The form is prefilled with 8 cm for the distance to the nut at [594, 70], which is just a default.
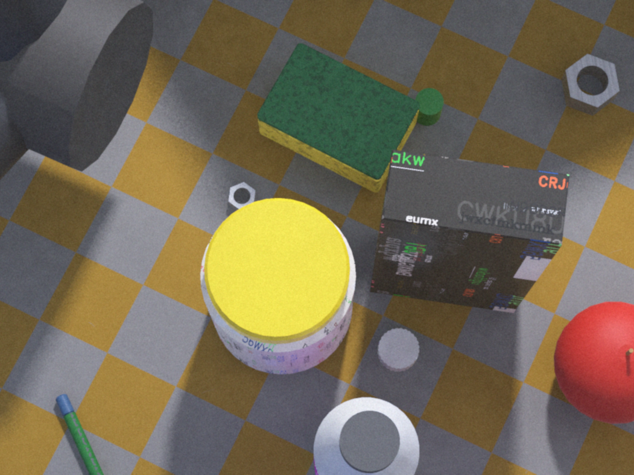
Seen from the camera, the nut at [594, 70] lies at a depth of 90 cm.
